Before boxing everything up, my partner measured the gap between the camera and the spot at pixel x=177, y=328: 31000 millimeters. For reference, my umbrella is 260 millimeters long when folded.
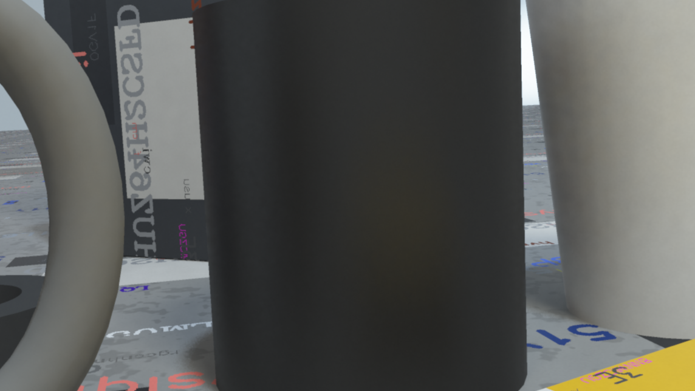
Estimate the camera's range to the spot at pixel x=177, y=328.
Roughly 222 millimeters. The 31000 millimeters figure must have the wrong number or unit.
